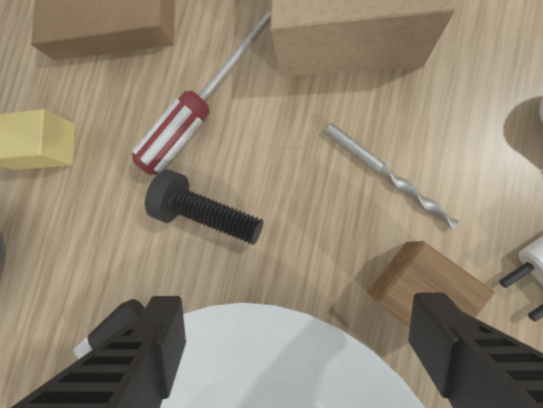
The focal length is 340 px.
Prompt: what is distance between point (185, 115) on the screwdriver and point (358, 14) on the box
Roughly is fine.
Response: 10cm

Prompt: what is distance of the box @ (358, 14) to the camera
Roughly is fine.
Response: 16cm

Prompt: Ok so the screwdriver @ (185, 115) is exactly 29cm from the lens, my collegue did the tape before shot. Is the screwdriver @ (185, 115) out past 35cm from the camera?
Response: no

